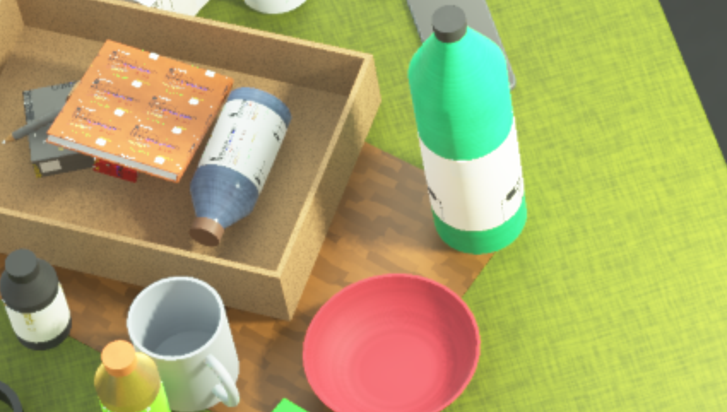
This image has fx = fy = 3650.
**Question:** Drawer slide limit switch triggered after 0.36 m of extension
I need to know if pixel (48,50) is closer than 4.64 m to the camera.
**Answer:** Yes.

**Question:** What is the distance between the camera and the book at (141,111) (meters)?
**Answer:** 3.41

